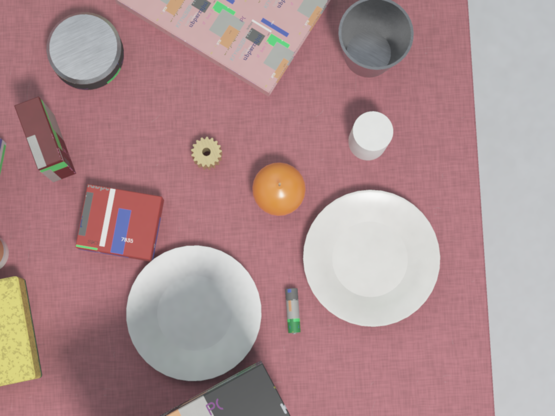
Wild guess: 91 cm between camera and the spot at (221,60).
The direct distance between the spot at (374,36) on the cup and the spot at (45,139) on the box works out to 40.1 cm.
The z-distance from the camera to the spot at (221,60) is 119.2 cm.
